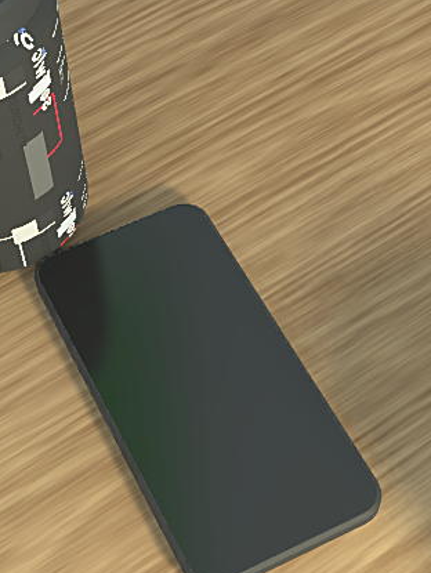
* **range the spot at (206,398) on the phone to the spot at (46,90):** 12.4 centimetres
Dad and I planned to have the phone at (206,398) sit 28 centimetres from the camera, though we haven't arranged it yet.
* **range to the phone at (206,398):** 44.5 centimetres
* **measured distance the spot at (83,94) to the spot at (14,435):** 17.3 centimetres
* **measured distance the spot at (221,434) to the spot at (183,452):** 1.6 centimetres
